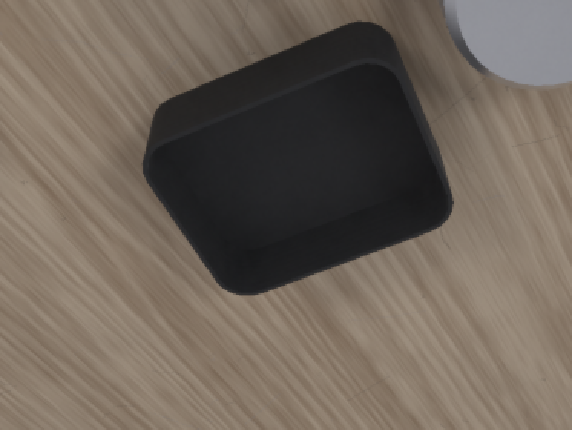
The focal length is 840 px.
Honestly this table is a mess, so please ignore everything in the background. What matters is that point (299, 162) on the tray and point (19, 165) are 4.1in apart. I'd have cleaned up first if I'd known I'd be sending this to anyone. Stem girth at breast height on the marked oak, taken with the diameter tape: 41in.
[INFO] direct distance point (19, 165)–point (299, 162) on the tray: 4.1in.
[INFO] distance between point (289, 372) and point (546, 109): 6.6in.
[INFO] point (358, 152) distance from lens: 12.5in.
